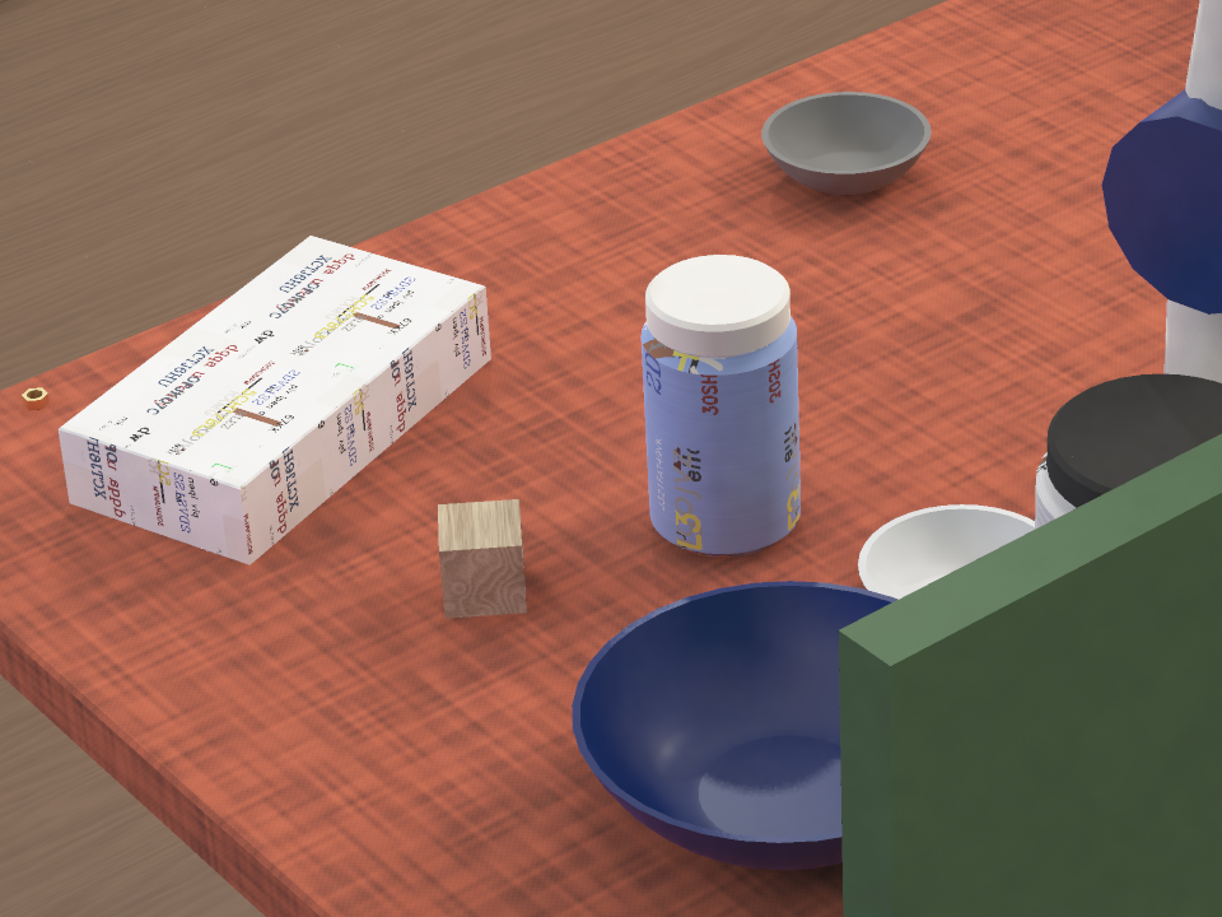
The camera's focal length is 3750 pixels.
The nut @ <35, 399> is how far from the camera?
1.59 metres
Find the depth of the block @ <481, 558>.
1.44 metres
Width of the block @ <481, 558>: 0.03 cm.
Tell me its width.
About 0.03 metres, going by the photo. Is 0.03 cm a typo?
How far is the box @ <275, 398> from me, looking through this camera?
1.52 metres
